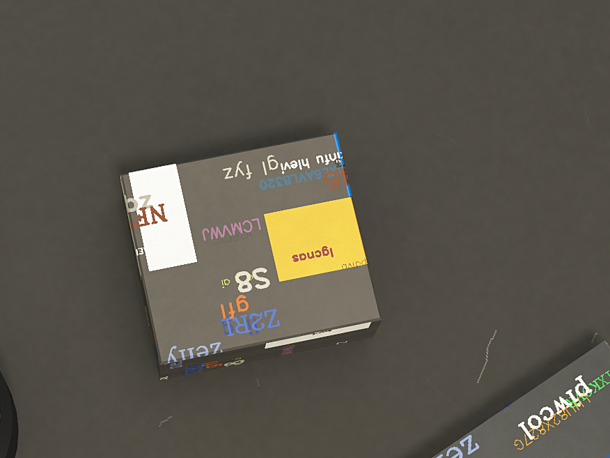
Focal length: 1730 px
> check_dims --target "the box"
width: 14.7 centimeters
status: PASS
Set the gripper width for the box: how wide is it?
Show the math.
Physical size = 14.7 cm (your figure)
There's nothing to calculate: the width is 14.7 cm.
